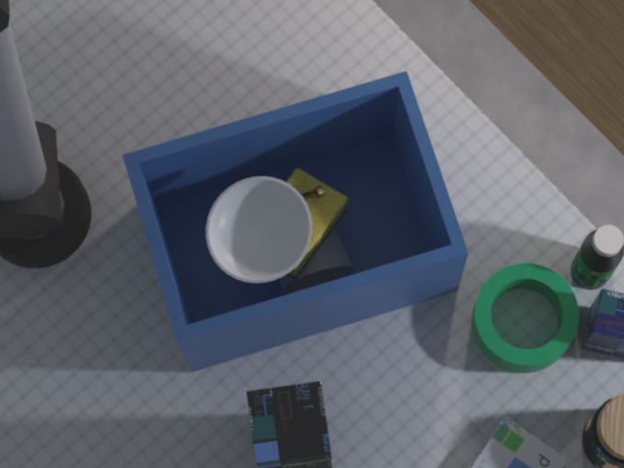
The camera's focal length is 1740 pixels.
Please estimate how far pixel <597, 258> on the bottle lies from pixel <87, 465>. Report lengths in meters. 0.58
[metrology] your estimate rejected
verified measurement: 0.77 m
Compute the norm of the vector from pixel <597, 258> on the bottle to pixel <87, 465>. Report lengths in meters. 0.77
